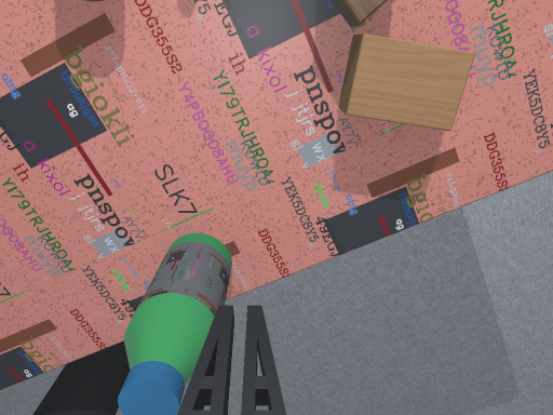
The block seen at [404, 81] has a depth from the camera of 23.6 centimetres.
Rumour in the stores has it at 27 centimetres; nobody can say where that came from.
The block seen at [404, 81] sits 23.6 centimetres from the camera.
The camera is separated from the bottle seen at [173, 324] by 21.8 centimetres.
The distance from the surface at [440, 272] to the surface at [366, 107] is 100.8 centimetres.
